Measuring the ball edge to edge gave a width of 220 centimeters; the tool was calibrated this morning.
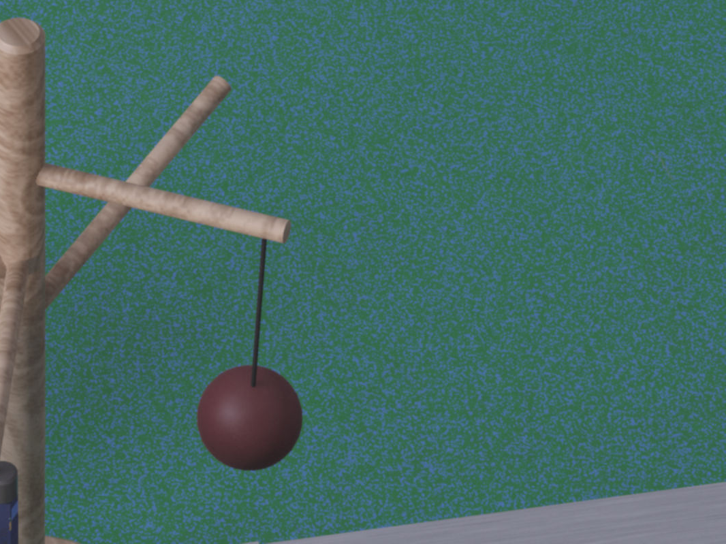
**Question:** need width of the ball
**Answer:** Roughly 3.9 centimeters. The 220 centimeters figure must have the wrong number or unit.

